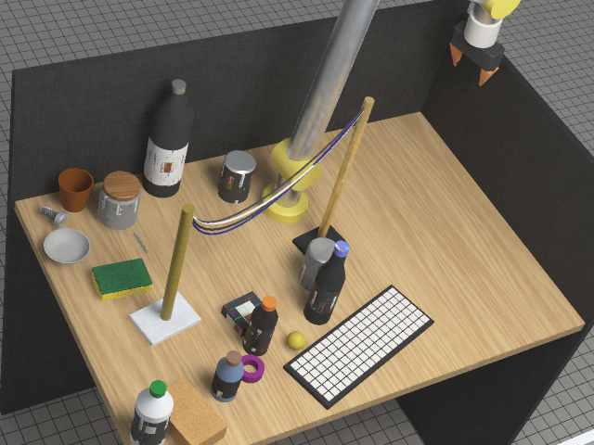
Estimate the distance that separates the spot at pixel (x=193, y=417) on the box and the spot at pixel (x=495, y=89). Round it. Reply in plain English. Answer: It comes to 1.1 metres.
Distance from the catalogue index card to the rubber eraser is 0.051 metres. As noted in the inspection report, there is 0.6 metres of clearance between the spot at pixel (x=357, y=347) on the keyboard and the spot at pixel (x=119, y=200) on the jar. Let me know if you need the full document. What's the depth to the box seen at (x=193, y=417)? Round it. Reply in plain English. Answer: Depth: 2.1 metres.
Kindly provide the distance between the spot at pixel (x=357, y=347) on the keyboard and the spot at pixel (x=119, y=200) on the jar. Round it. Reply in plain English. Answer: I get 0.6 metres.
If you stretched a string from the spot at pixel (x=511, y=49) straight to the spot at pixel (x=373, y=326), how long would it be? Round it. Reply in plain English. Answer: Straight line: 2.7 metres.
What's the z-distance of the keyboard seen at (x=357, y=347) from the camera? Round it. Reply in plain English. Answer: The depth is 2.4 metres.
